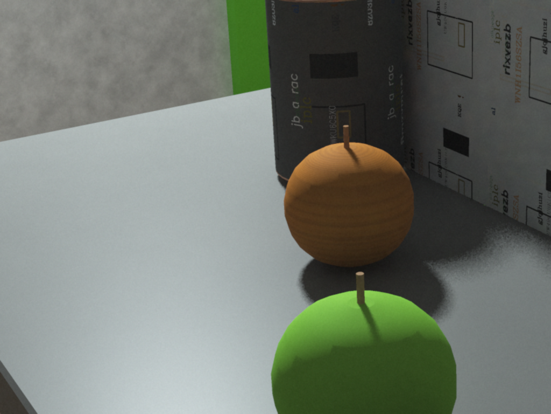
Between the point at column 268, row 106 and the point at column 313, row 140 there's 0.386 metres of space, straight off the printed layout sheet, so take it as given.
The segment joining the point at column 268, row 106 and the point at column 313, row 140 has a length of 0.386 metres.
